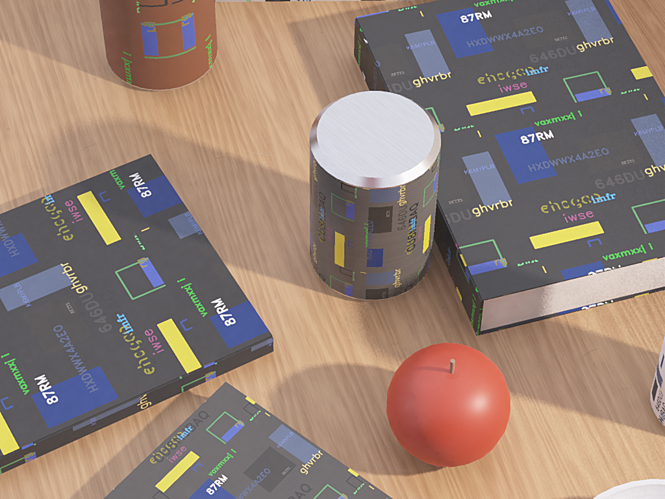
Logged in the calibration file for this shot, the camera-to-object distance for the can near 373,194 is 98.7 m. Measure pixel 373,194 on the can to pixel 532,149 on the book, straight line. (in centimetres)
~15.3 cm.

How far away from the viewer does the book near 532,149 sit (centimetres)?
~109.8 cm.

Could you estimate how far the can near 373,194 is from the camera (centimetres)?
98.7 m can't be right. It looks like about 98.7 cm.

